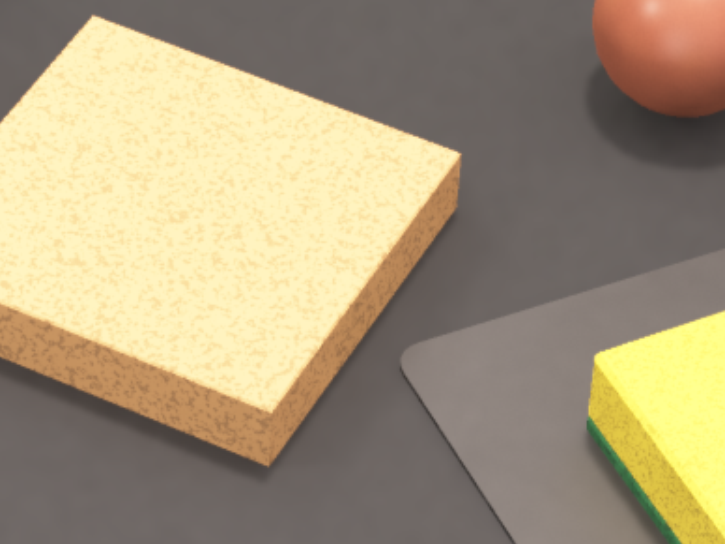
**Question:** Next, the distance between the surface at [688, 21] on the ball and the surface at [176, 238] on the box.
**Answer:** 0.19 m

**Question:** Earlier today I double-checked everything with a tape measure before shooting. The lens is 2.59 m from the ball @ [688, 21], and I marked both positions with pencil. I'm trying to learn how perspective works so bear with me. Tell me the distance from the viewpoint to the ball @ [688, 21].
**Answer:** 2.59 m

